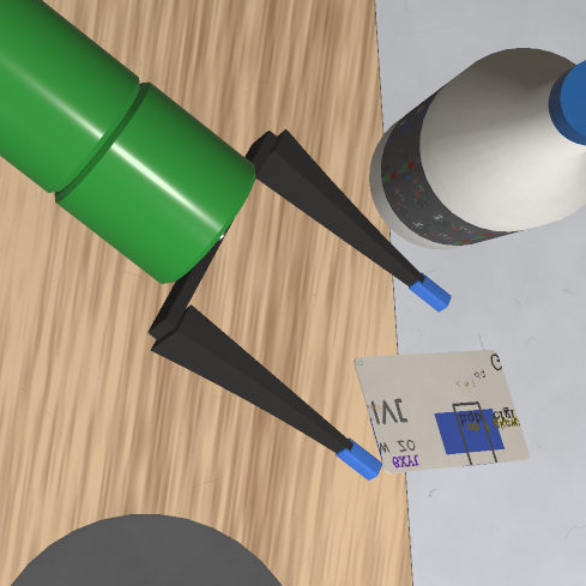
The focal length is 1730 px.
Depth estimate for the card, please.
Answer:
78.4 cm
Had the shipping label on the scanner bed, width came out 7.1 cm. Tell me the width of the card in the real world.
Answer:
5.4 cm
